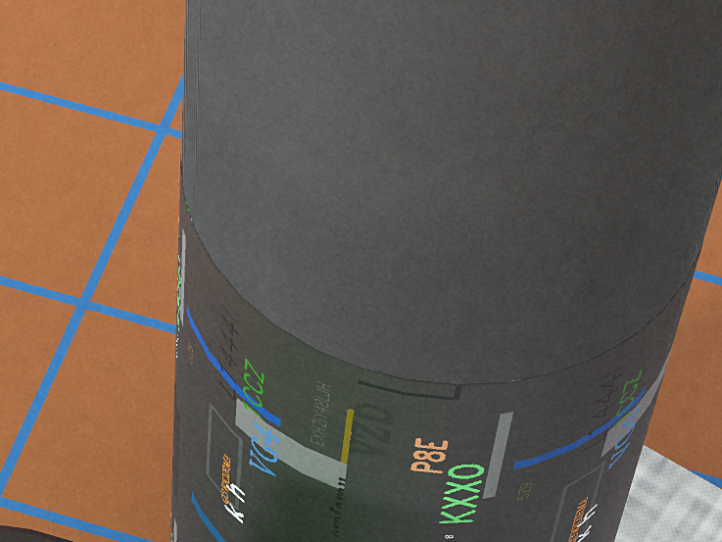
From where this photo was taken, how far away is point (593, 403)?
It's about 15.7 in away.
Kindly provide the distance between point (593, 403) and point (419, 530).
About 1.6 in.
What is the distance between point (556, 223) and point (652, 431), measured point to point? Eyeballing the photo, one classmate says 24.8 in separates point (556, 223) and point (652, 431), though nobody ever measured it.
They're about 8.8 in apart.
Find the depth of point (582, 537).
The camera is 17.3 in from point (582, 537).
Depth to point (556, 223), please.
That's 13.9 in.
